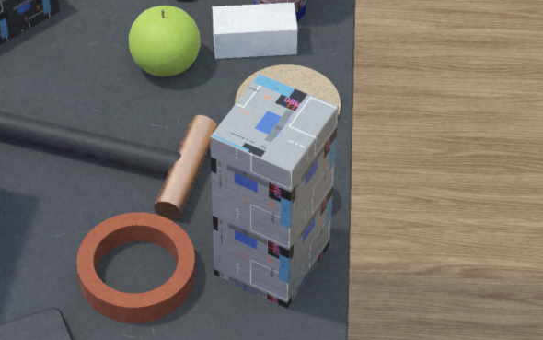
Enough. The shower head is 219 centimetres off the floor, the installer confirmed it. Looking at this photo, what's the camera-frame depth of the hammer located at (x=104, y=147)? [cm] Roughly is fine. about 147 centimetres
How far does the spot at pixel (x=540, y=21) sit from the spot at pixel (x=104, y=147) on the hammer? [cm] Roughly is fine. about 147 centimetres
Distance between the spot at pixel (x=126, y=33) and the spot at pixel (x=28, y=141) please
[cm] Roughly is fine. about 18 centimetres
